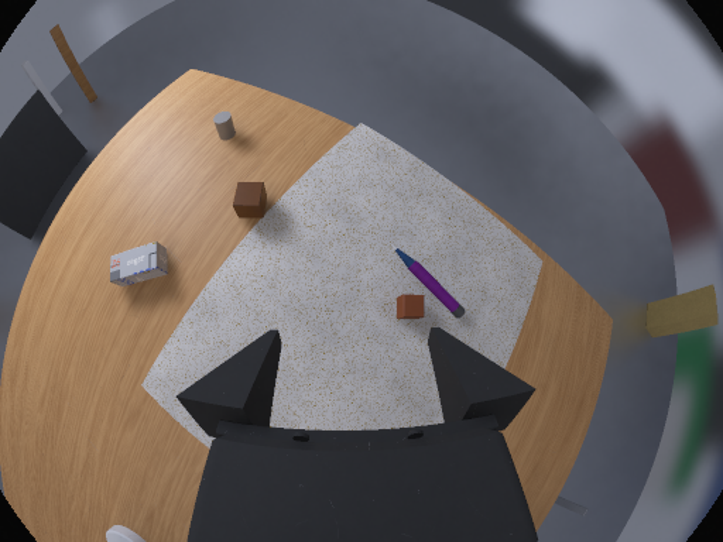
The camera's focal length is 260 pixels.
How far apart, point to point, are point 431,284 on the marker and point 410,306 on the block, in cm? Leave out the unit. 4.2
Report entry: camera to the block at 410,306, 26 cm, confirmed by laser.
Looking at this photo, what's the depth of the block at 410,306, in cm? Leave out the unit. 26
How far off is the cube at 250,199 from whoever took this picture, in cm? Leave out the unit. 25.1
